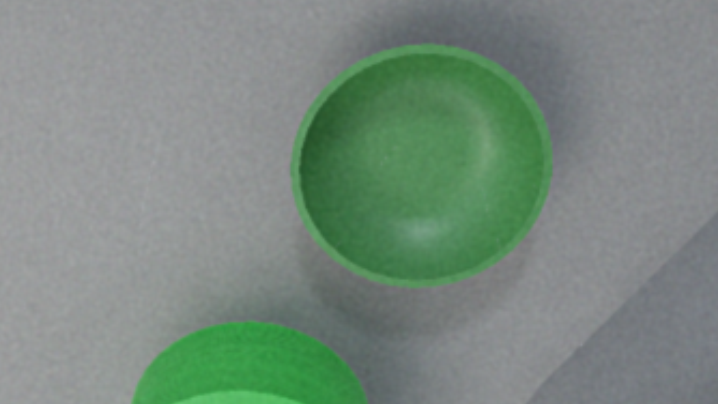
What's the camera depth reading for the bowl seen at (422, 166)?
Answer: approx. 38.7 centimetres
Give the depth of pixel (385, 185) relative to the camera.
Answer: approx. 39 centimetres
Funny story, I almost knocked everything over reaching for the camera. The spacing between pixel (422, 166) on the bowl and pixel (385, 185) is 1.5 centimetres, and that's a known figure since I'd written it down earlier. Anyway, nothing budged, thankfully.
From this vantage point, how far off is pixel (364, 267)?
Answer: approx. 38.2 centimetres
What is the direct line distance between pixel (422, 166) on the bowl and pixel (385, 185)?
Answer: 1.5 centimetres
